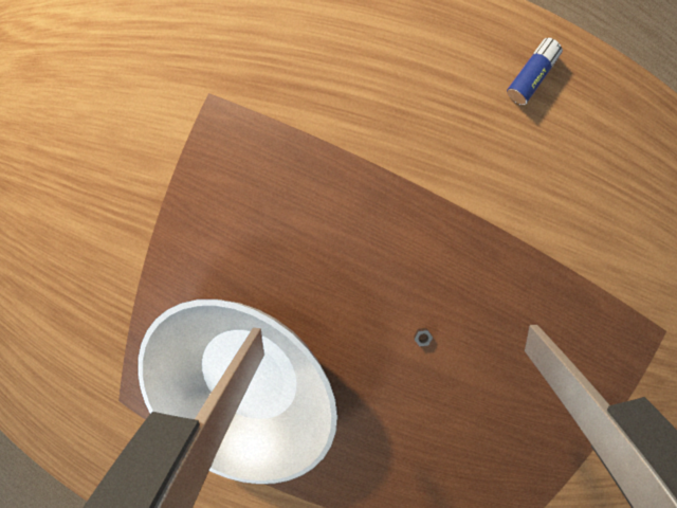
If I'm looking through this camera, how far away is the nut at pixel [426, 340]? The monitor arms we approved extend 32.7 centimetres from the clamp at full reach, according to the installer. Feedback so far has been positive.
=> 19.9 centimetres.
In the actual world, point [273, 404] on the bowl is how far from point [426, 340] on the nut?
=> 11 centimetres.
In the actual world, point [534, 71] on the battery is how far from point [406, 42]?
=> 7.8 centimetres.
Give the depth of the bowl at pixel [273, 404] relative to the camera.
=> 21.5 centimetres.
